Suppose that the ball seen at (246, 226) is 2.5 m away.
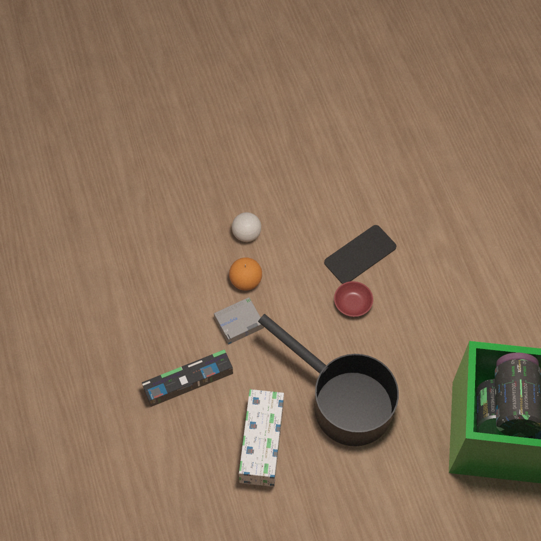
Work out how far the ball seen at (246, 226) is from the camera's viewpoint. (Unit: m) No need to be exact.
2.5
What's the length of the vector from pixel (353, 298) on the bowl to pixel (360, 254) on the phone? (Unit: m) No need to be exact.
0.1
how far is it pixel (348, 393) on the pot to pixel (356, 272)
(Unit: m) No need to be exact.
0.3
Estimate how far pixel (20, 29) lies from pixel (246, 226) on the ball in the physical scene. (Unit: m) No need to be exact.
0.8
